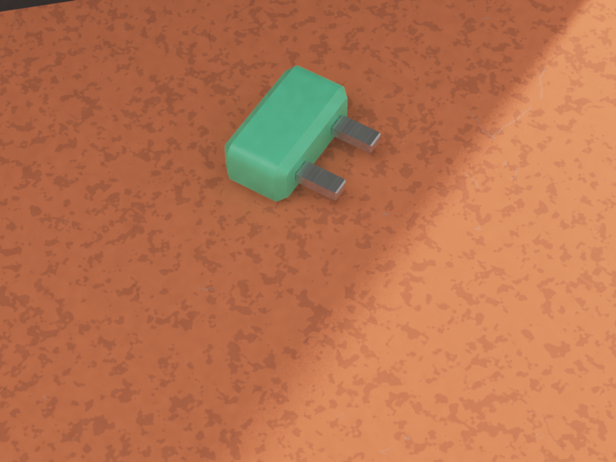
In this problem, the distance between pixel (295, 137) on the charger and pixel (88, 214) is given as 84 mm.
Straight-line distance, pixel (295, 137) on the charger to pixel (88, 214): 84 mm.
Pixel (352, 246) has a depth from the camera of 535 mm.
